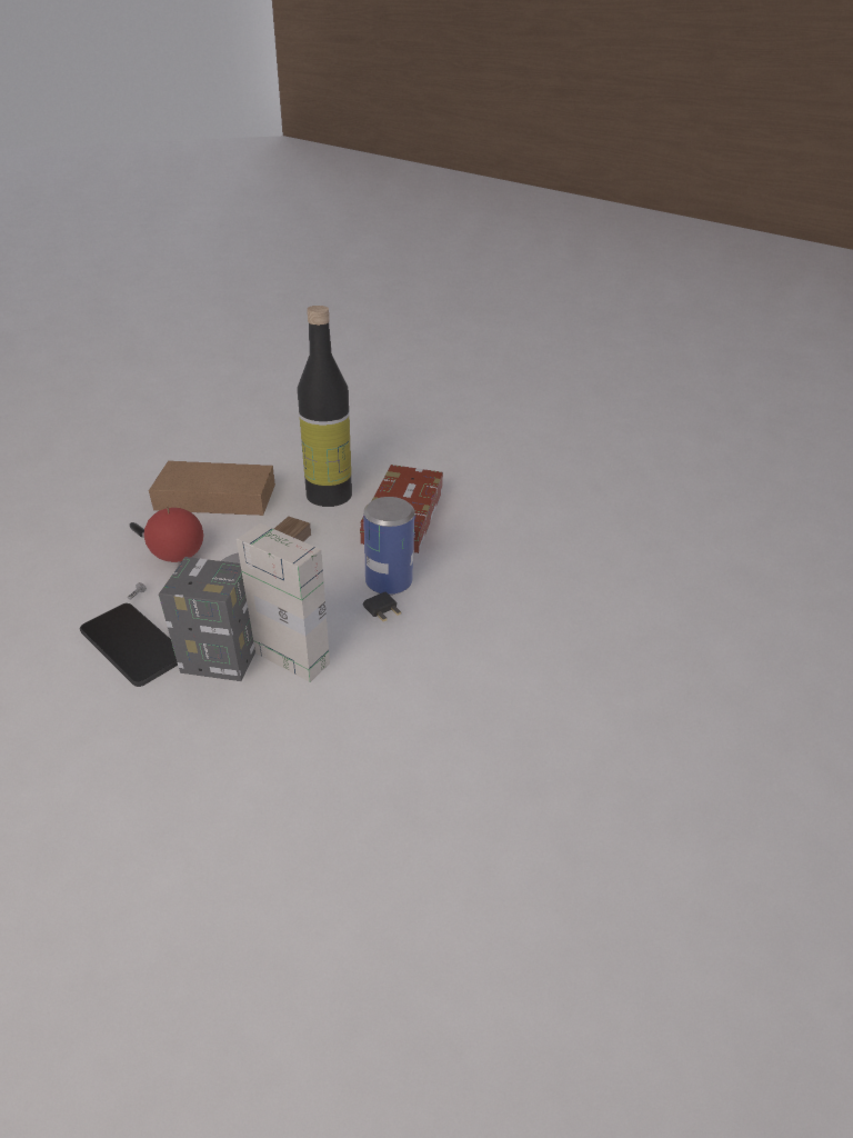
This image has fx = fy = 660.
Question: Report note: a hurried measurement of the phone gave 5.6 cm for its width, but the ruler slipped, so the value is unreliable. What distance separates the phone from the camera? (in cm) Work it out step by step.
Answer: True size ≈ 7.0 cm
Opposite edges: (111, 662), (151, 622)
Size in the image = √((151 - 111)² + (662 - 622)²) = 57 px
Depth = focal length · true size / size in the image = 660 · 7.0 / 57 = 81.1 cm
